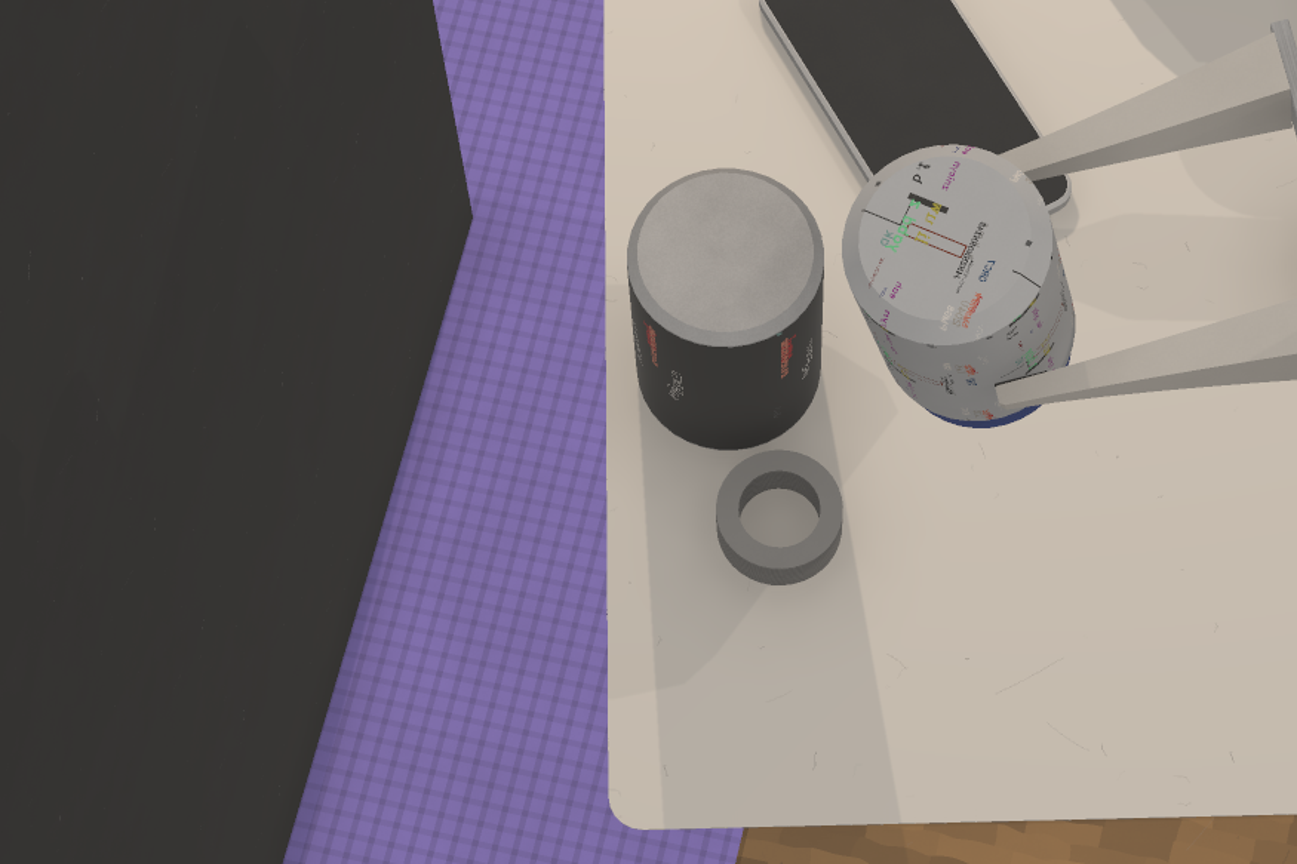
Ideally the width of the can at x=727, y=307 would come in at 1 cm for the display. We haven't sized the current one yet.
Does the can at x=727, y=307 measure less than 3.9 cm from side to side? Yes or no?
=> no
